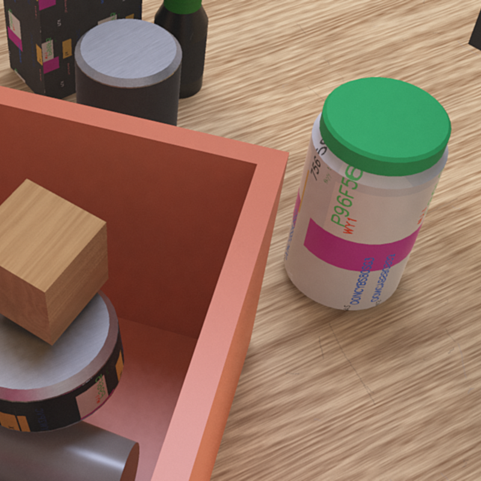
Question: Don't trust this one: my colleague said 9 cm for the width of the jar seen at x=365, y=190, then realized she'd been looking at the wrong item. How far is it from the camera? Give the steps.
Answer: Actual size ≈ 7.8 cm
Endpoints: (303, 169), (424, 216)
Size in pixels = √((424 - 303)² + (216 - 169)²) = 130 px
Focal length ≈ 900 px
Depth = focal length × actual size / size in pixels = 900 × 7.8 / 130 = 54.0 cm
